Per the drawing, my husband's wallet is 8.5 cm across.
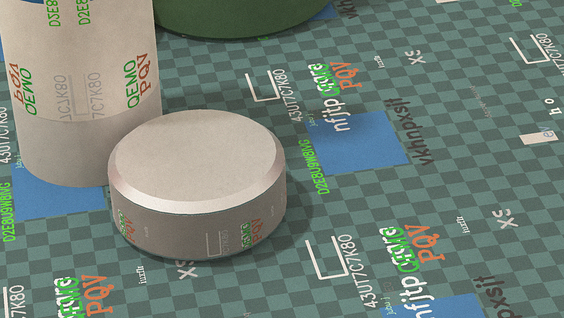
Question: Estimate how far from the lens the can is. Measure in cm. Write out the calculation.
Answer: Actual size: about 8.3 cm
Opposite edges: (109, 188), (285, 182)
Size in the image = sqrt((285 - 109)^2 + (188 - 182)^2) = 176 px
Focal length: about 1450 px
Depth = focal length * actual size / size in the image = 1450 * 8.3 / 176 = 68.4 cm
